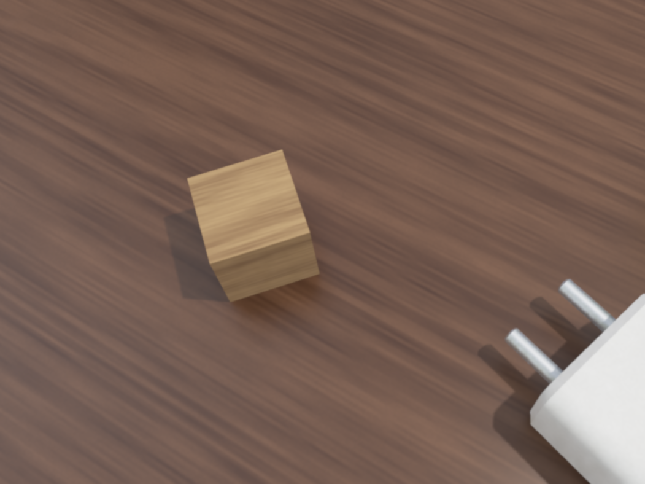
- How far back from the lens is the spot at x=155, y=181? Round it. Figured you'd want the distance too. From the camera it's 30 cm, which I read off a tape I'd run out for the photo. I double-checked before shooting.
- That's given as 30 cm.
